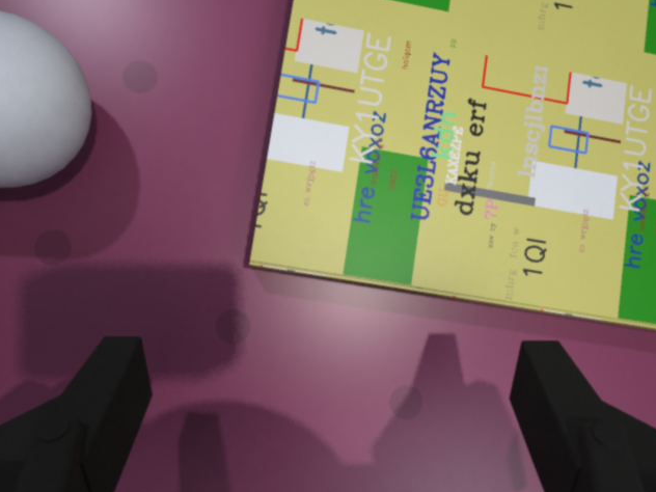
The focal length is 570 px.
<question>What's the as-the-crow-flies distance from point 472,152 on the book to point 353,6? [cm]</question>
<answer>4.9 centimetres</answer>
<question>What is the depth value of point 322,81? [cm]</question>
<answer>14.5 centimetres</answer>
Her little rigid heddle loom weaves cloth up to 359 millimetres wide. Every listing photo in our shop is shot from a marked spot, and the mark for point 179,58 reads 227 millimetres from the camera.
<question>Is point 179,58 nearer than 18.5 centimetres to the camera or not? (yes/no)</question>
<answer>no</answer>
